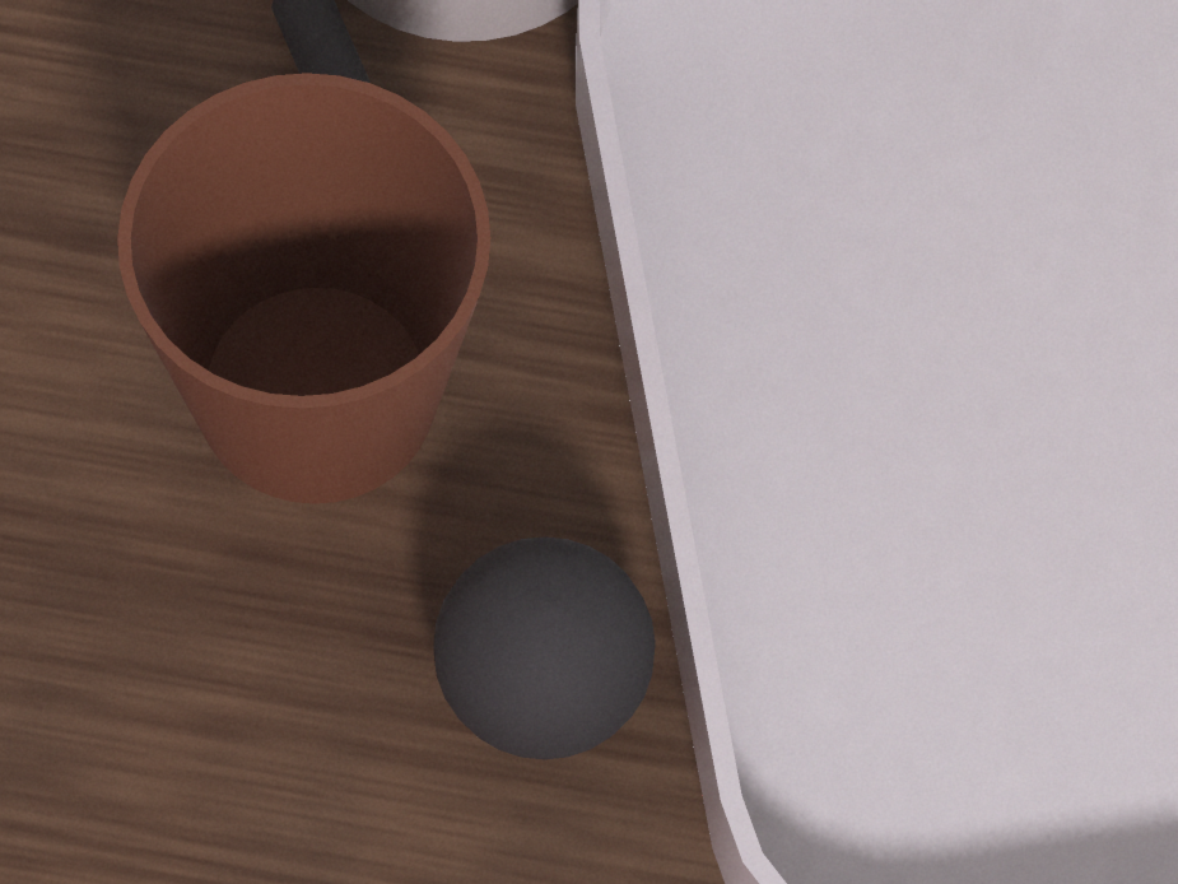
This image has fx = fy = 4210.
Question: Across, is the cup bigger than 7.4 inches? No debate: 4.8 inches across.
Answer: No

